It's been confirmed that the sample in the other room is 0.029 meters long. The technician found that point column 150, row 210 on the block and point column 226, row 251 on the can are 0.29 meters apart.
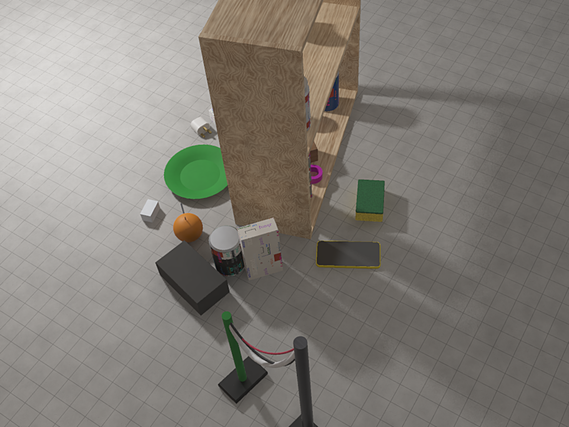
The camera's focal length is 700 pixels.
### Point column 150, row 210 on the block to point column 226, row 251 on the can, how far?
0.29 meters

